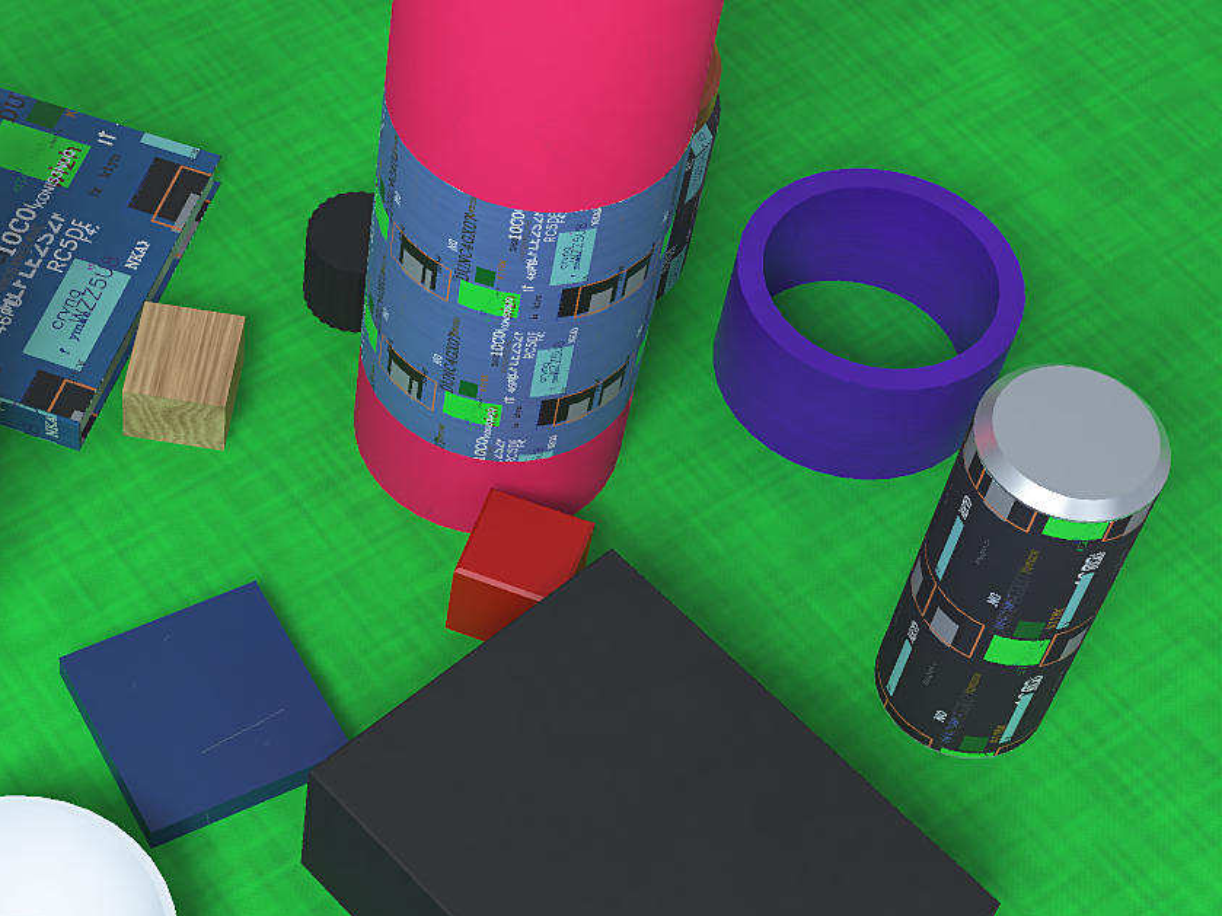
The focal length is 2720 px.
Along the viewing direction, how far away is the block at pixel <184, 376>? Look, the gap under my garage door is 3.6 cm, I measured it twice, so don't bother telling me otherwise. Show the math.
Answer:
True size ≈ 3.5 cm
Opposite edges: (129, 367), (238, 384)
Size in pixels = √((238 - 129)² + (384 - 367)²) = 110 px
Depth = focal length · true size / size in pixels = 2720 · 3.5 / 110 = 86.5 cm
